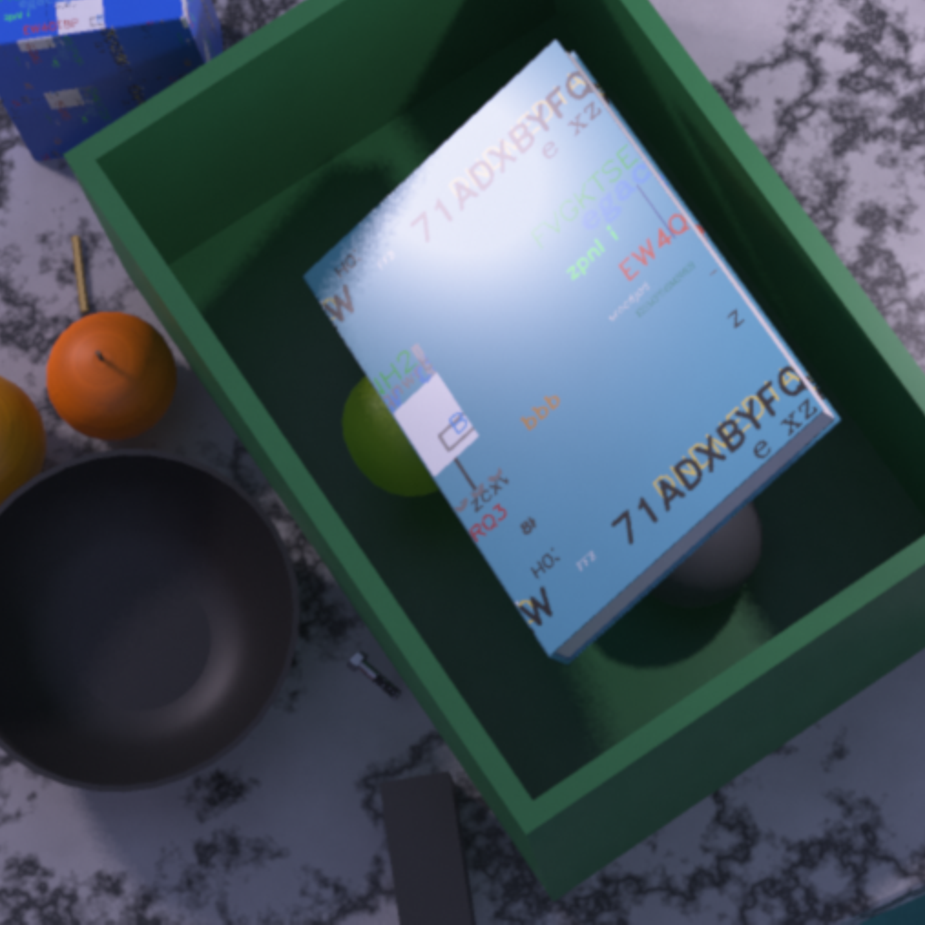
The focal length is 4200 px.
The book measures 0.17 metres across.
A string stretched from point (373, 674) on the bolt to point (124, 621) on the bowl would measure 0.12 metres.
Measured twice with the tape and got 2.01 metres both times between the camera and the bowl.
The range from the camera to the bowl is 2.01 metres.
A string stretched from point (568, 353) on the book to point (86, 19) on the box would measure 0.28 metres.
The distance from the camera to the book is 1.88 metres.
